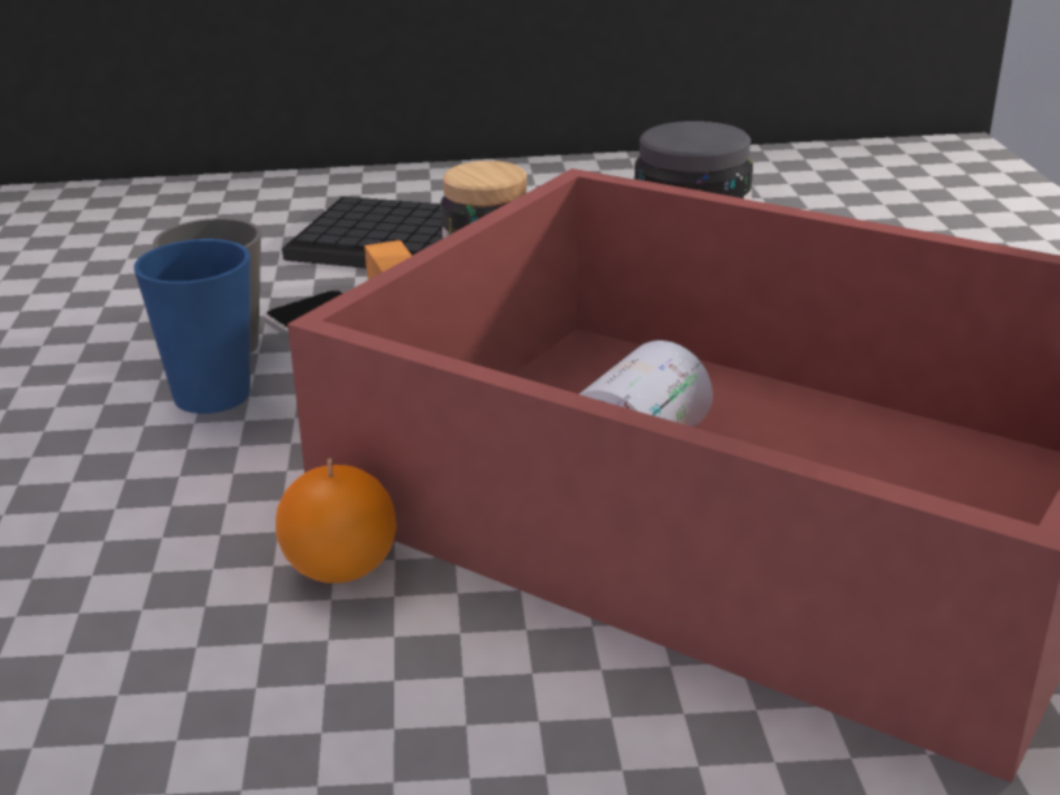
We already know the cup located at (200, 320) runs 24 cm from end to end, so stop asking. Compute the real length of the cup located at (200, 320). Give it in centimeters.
24 cm
